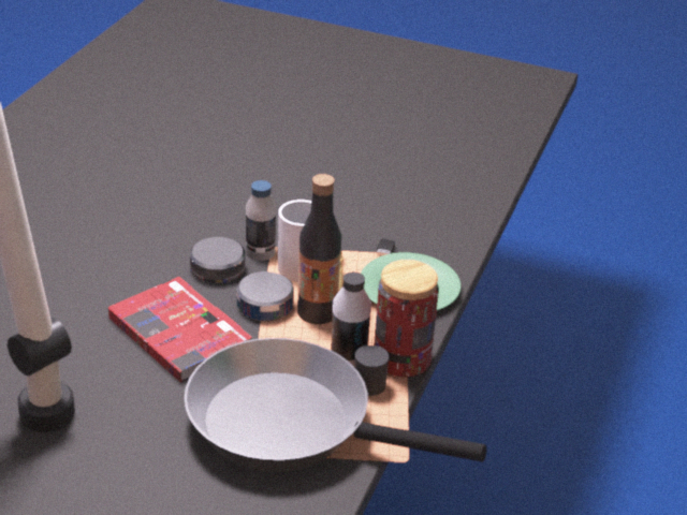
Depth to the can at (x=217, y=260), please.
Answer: About 1.91 m.
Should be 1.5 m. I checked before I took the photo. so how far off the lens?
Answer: 1.5 m.
